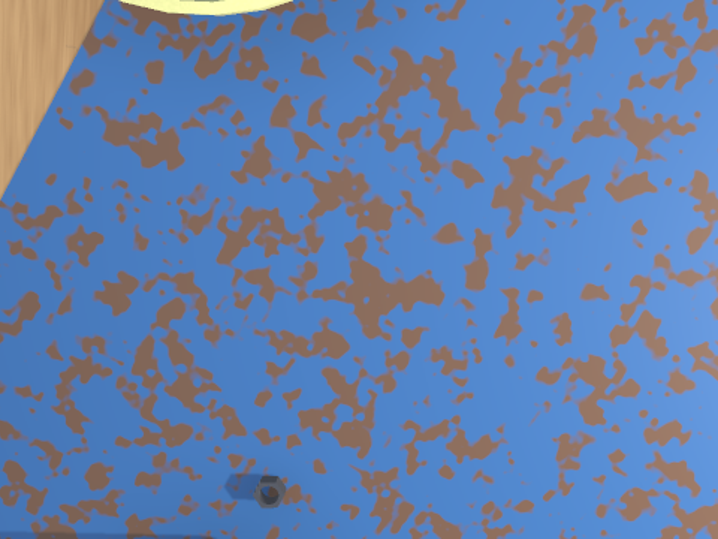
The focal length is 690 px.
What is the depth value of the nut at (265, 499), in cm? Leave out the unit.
24.6
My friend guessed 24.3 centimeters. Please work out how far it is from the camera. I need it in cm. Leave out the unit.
24.6
